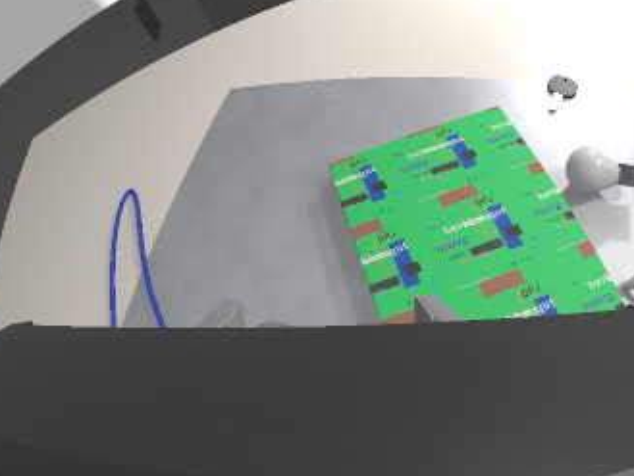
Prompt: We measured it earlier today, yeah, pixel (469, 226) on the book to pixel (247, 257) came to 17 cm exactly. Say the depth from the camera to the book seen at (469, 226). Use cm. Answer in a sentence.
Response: That's 26.7 cm.

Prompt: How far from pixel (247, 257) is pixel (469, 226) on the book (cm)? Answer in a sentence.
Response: I get 17 cm.

